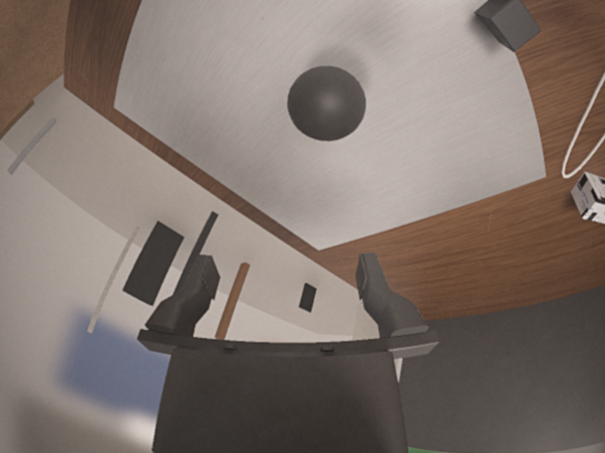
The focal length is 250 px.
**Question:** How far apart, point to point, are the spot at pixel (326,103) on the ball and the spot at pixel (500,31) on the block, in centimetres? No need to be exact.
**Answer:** Estimated: 15 cm.

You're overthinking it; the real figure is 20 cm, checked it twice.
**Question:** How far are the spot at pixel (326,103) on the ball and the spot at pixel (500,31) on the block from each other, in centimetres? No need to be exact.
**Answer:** It comes to 20 cm.

